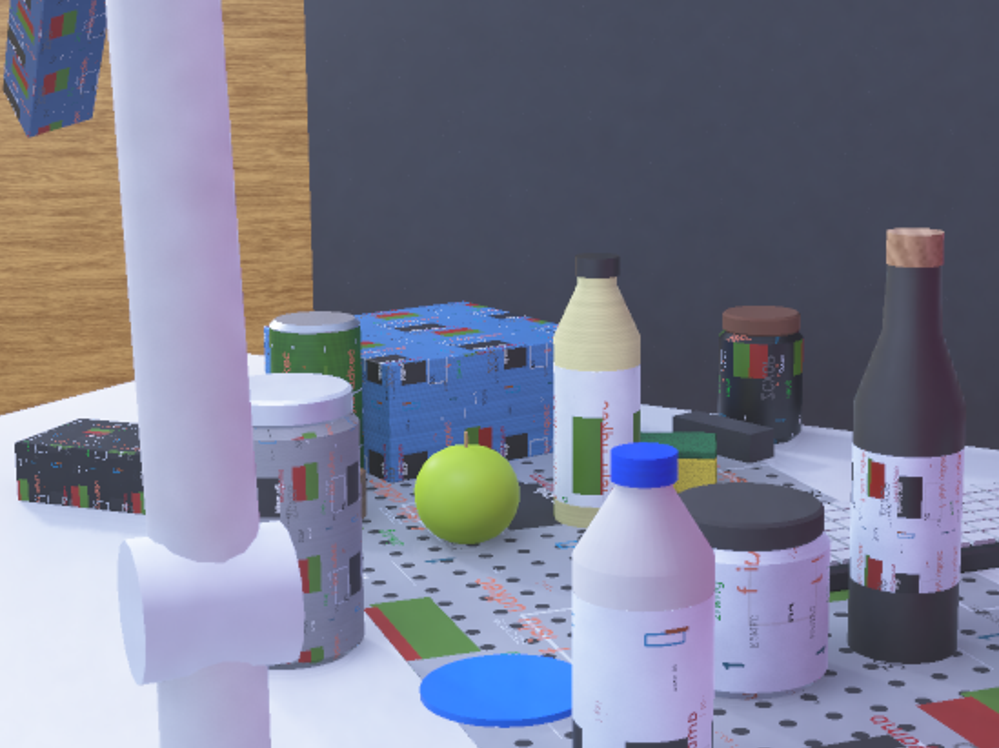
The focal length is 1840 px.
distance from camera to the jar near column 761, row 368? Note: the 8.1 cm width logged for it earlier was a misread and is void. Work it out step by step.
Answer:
True span: about 6.5 cm
Endpoints: (720, 373), (802, 375)
Span in pixels = sqrt((802 - 720)^2 + (375 - 373)^2) = 82 px
Depth = focal length * true span / span in pixels = 1840 * 6.5 / 82 = 145.9 cm
